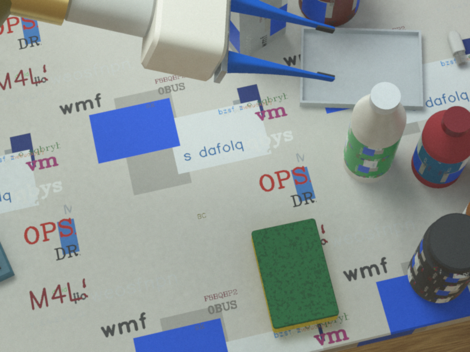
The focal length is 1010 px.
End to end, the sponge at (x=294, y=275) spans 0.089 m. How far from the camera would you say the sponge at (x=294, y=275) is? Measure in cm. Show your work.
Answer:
Actual size = 8.9 cm (as stated)
Edges: (283, 224), (306, 325)
Size in pixels = sqrt((306 - 283)^2 + (325 - 224)^2) = 104 px
Distance = focal length * actual size / size in pixels = 1010 * 8.9 / 104 = 86.4 cm
